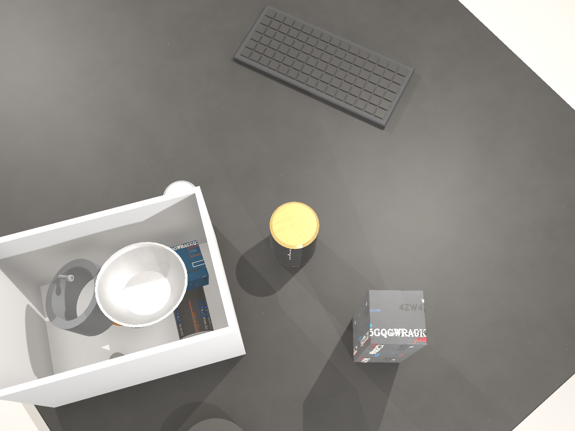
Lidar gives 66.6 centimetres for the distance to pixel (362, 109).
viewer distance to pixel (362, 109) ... 66.6 centimetres
